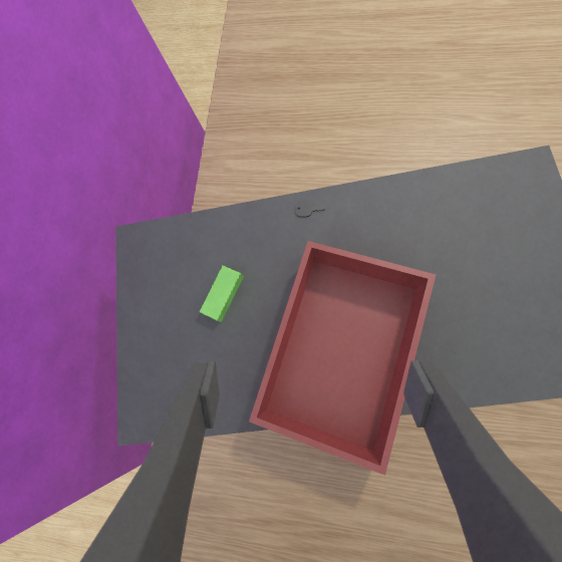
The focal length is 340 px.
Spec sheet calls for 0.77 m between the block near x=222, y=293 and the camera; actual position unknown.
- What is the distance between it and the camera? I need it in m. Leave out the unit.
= 0.484
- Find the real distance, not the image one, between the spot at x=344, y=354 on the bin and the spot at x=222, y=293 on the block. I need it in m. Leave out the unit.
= 0.191
